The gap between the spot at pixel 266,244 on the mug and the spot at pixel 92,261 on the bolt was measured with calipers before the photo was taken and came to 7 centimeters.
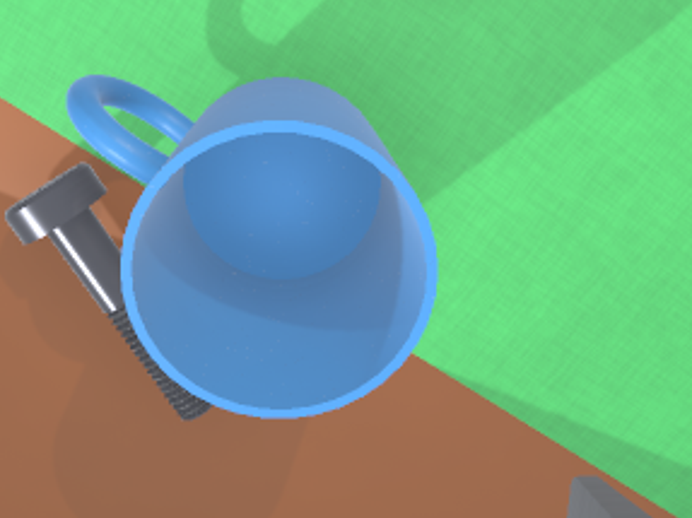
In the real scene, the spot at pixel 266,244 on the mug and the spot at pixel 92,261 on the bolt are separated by 7 centimeters, point to point.
